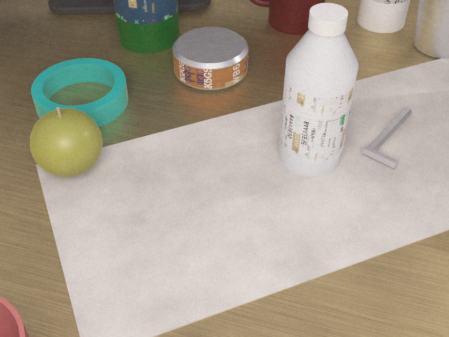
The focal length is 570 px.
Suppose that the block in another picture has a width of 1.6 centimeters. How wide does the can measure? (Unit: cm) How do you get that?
Distance from the camera ≈ 62.7 cm
Edges: (173, 58), (247, 58)
Size in pixels = 247 - 173 = 74 px
True size = distance from the camera * size in pixels / focal length = 62.7 * 74 / 570 = 8.1 cm
